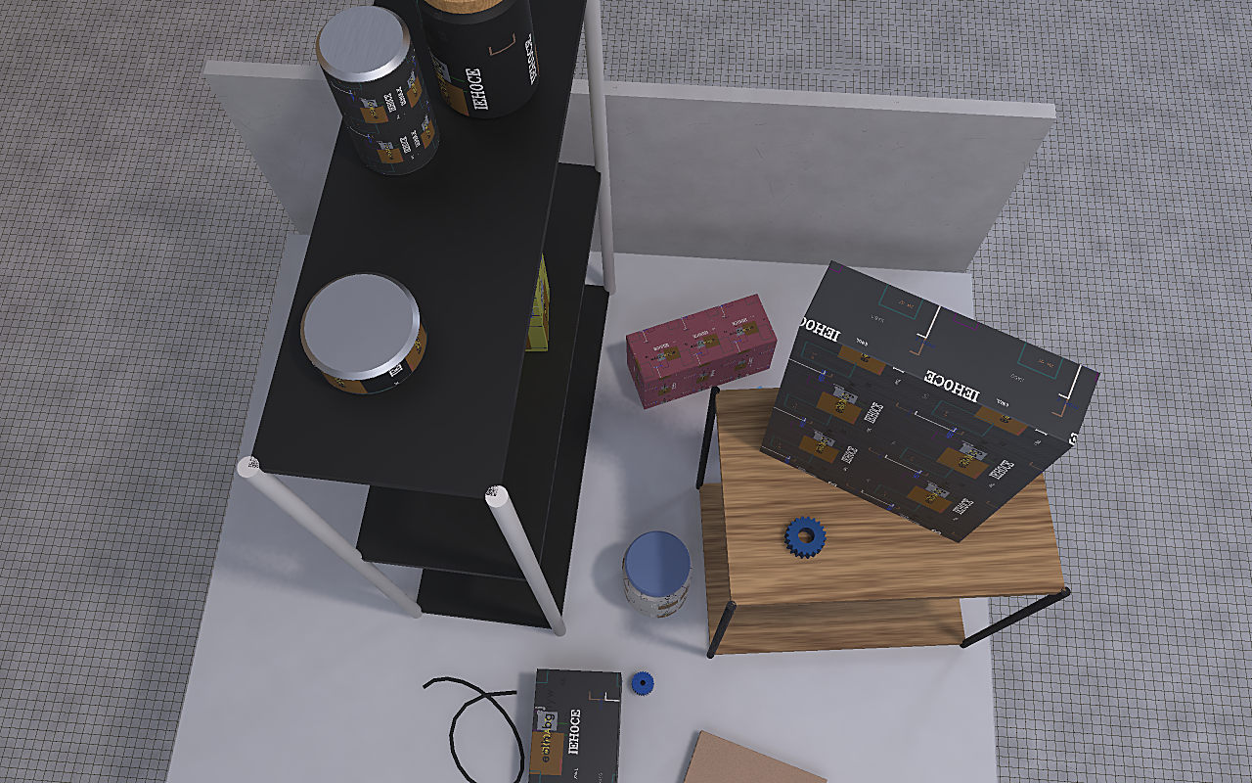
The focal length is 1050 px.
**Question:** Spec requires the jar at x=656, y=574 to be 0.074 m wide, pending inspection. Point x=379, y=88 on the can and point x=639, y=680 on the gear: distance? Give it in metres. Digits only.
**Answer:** 0.77

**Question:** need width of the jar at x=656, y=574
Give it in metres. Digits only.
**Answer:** 0.075

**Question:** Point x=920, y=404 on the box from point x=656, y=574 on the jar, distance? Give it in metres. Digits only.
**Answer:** 0.481

